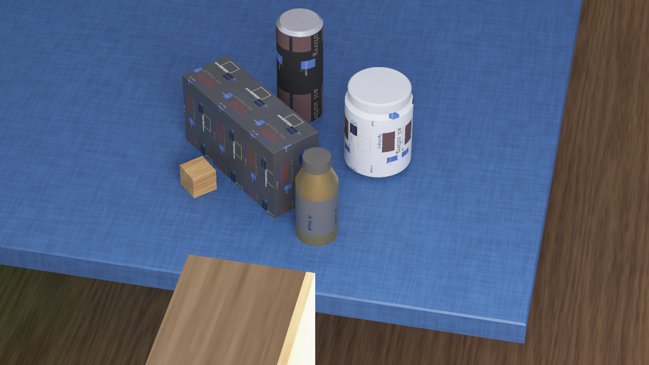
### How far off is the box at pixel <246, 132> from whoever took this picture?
approx. 1.89 meters

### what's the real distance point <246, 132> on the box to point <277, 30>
approx. 0.15 meters

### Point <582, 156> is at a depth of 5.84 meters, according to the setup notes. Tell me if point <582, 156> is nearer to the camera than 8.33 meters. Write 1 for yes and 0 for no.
1

